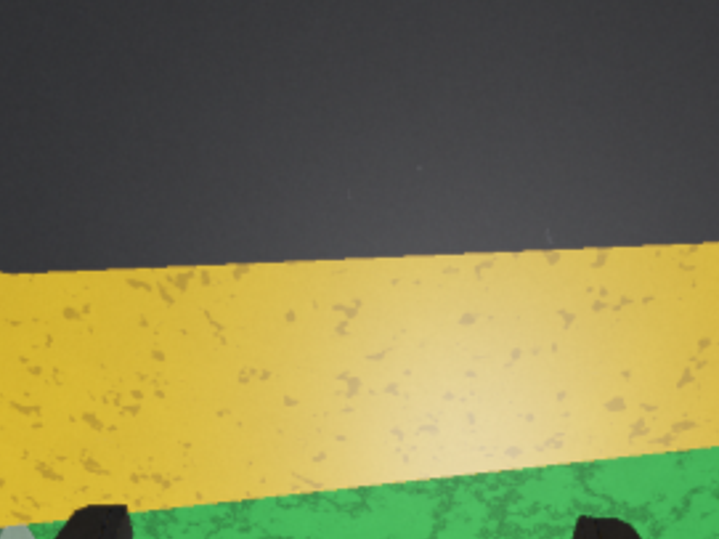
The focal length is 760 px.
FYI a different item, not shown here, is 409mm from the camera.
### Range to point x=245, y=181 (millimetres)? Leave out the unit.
280

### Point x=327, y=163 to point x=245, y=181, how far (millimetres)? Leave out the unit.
31

